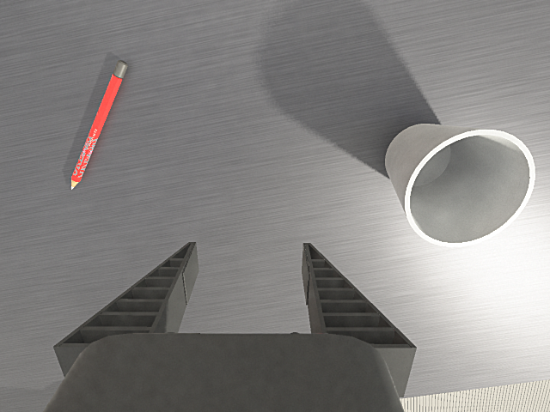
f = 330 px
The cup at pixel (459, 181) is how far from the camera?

0.254 m.

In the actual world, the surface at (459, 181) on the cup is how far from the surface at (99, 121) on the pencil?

0.279 m.

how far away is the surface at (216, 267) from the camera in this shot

0.314 m.

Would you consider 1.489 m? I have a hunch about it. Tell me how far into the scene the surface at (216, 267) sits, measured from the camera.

0.314 m.

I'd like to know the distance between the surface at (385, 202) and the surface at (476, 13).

0.15 m.

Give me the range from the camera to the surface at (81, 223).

0.292 m.

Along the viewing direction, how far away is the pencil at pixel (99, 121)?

0.248 m.

